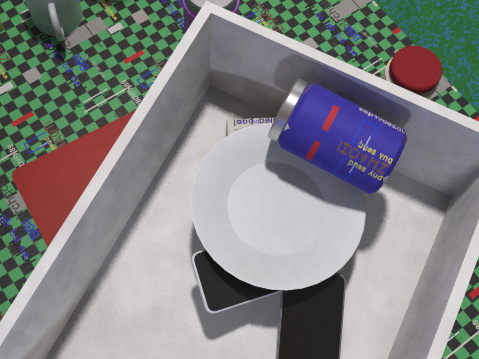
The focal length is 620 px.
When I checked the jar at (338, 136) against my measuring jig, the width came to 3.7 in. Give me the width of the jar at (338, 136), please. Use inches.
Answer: 3.7 in
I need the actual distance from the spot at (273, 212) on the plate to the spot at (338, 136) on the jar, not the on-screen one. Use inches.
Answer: 5.7 in
